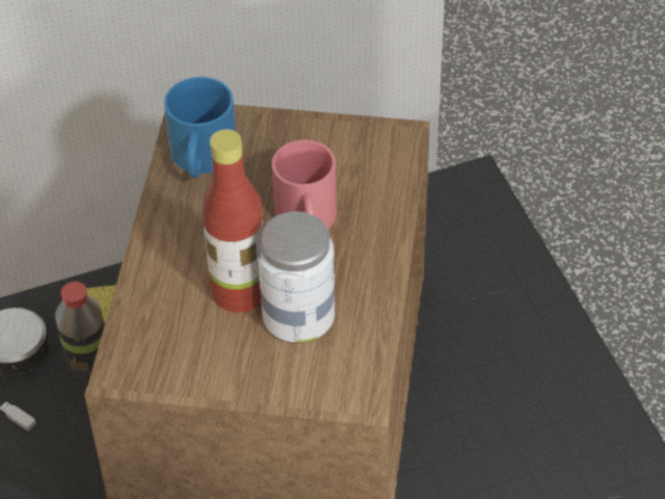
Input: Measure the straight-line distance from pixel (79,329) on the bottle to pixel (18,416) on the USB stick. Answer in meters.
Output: 0.14
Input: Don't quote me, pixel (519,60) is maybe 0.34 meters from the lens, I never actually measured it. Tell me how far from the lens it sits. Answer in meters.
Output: 3.4
